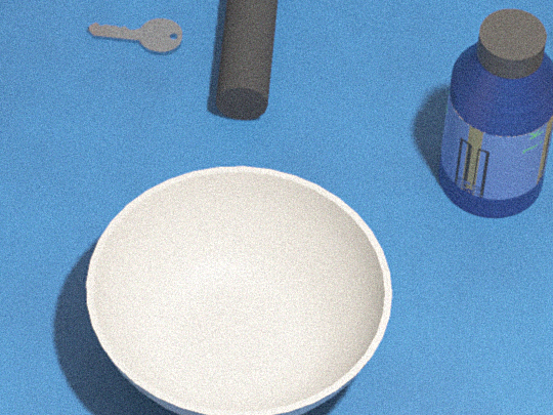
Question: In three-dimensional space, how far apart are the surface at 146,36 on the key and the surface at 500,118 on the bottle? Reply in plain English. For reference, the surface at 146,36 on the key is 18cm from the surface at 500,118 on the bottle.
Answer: The stated value is 18cm.

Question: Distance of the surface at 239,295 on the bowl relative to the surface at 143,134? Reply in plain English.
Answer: 9cm

